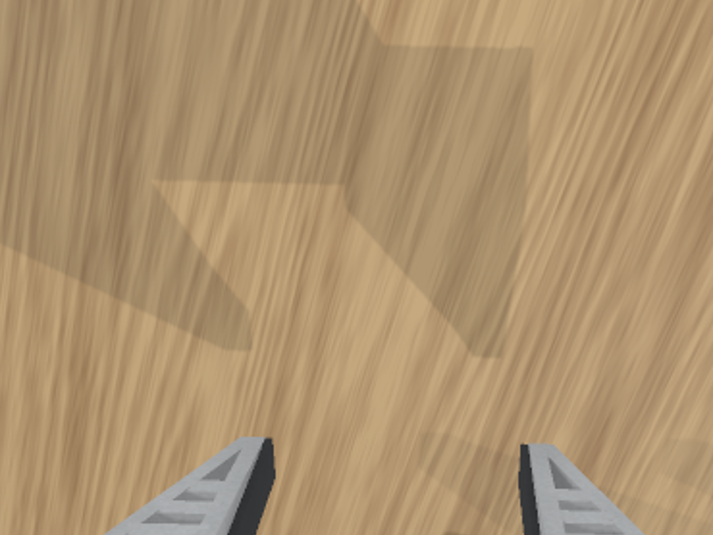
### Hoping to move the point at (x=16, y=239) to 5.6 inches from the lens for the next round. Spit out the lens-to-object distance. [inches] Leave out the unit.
7.2

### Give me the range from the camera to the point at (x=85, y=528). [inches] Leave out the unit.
8.1

